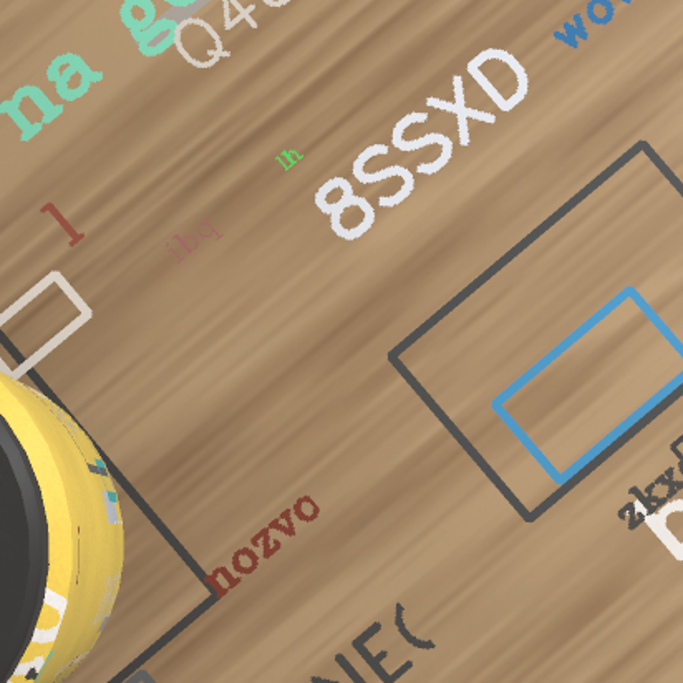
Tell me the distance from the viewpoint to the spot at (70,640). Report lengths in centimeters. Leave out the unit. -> 44.3
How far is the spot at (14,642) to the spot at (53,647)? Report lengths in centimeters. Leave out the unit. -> 2.3
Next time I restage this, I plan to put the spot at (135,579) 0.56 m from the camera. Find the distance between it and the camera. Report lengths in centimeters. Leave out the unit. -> 53.6
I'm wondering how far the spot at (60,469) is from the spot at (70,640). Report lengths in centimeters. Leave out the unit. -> 4.5
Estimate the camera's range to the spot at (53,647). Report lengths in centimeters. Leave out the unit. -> 41
